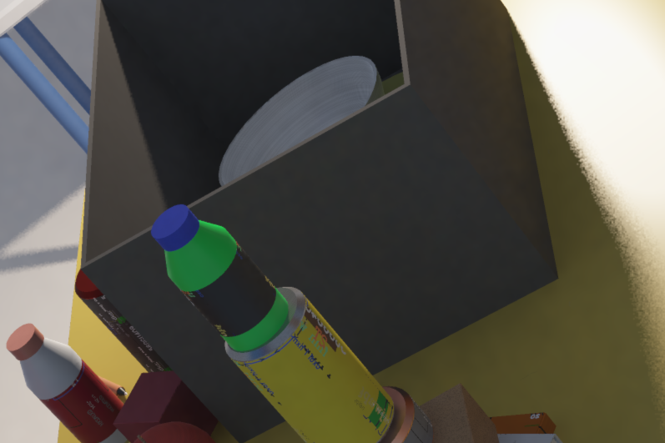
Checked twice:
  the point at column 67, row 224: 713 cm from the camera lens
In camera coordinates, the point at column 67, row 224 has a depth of 713 cm.
